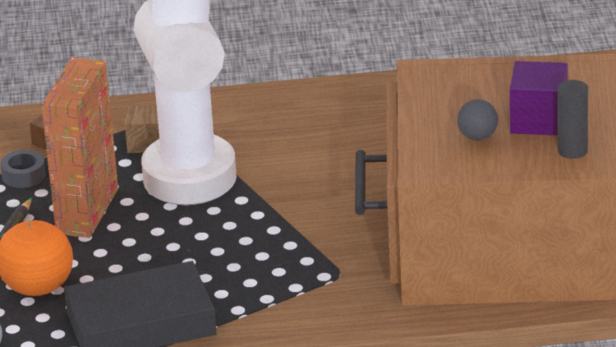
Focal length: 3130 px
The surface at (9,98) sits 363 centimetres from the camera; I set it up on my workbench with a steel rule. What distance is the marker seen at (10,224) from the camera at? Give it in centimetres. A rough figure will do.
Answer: 246
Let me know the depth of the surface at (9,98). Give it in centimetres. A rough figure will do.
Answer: 363
